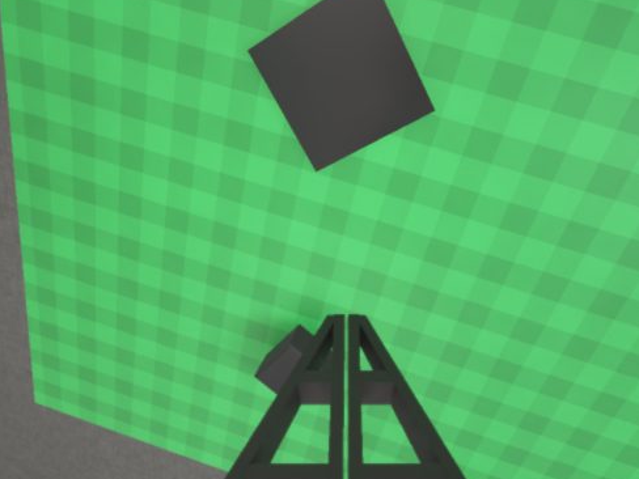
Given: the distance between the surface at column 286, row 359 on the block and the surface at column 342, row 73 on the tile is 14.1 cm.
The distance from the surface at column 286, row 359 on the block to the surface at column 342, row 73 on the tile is 14.1 cm.
